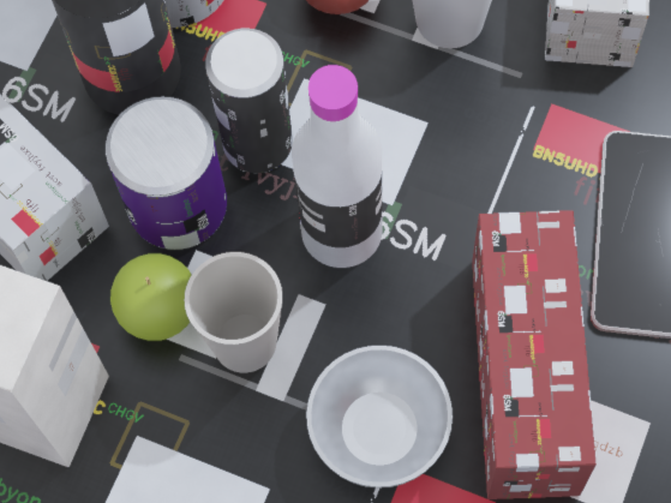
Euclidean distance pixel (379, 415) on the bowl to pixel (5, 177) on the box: 12.2 in.
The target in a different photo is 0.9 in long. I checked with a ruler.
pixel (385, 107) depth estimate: 48.3 in.
